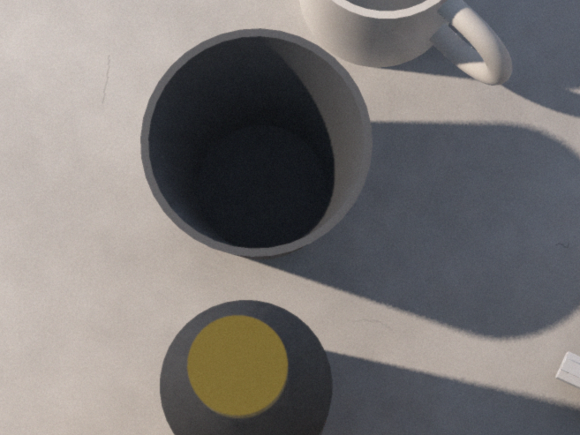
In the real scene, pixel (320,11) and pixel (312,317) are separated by 128 mm, point to point.
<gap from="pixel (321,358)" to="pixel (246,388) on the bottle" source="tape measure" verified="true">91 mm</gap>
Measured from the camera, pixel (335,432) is 793 mm away.
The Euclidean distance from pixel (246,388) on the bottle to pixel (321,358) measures 91 mm.
